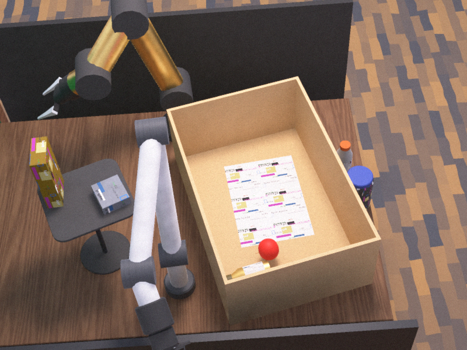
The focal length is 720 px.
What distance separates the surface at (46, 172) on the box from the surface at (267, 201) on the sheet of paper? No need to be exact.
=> 0.7 m
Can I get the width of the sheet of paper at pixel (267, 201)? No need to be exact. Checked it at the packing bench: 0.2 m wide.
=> 0.2 m
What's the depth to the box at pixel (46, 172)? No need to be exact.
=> 1.6 m
